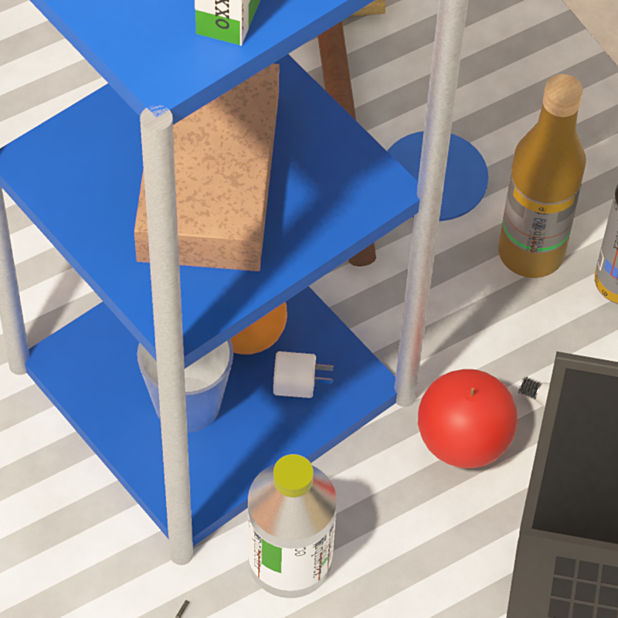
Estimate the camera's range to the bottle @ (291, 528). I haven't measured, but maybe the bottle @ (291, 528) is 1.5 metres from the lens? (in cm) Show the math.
Real size: about 6.7 cm
Edges: (248, 526), (334, 526)
Size in pixels = 334 - 248 = 86 px
Focal length: about 2160 px
Depth = focal length * real size / size in pixels = 2160 * 6.7 / 86 = 168.3 cm
